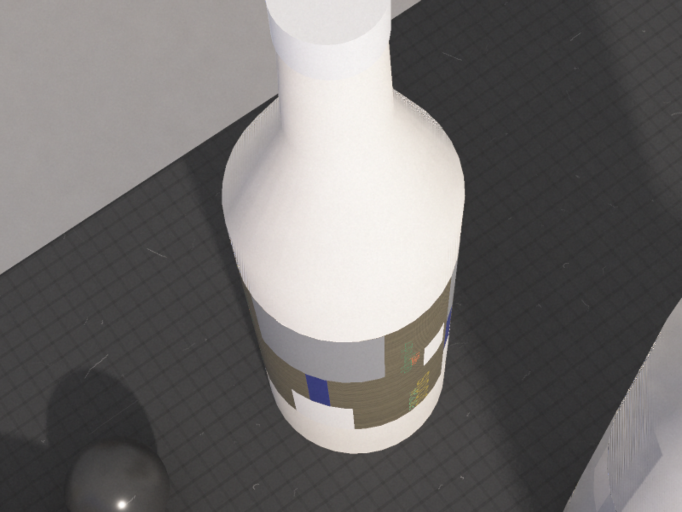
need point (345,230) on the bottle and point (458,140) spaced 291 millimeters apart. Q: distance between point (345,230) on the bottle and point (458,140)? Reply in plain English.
The distance from point (345,230) on the bottle to point (458,140) is 257 millimeters.

